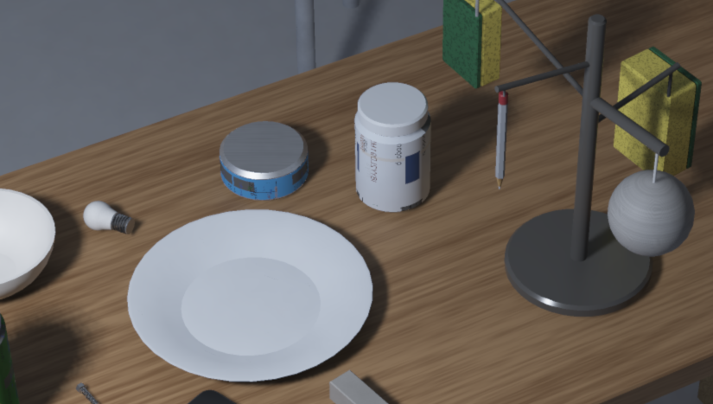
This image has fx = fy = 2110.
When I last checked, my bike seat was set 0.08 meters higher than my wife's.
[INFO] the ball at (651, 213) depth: 1.77 meters
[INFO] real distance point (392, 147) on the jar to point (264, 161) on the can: 0.14 meters
